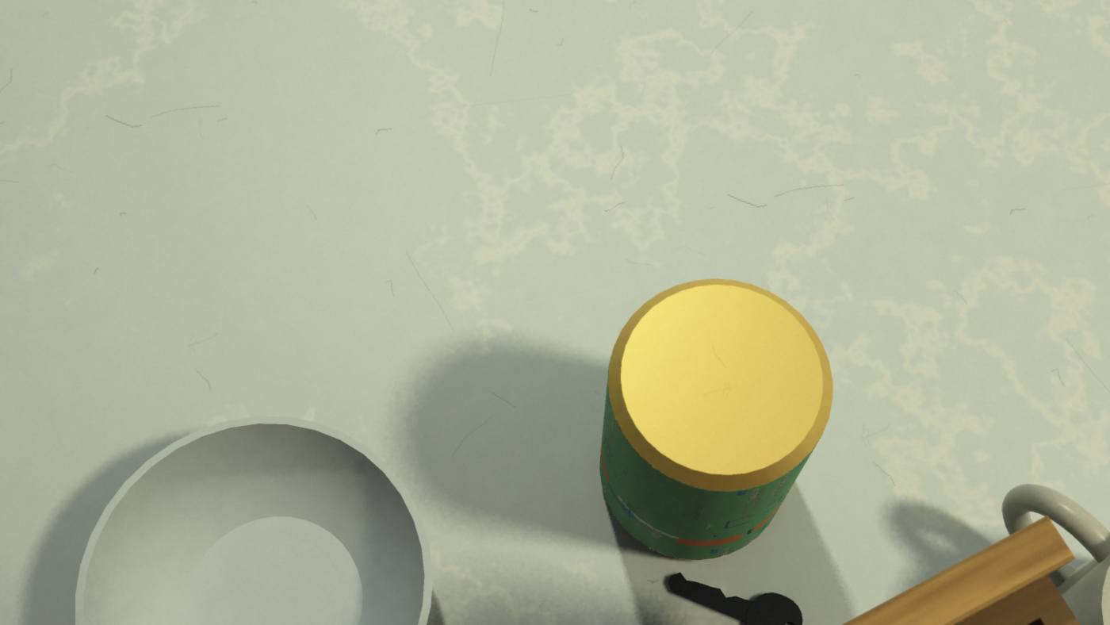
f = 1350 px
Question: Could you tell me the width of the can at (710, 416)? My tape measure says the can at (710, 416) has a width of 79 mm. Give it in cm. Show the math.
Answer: True size ≈ 7.9 cm (given)
So the width is 7.9 cm.
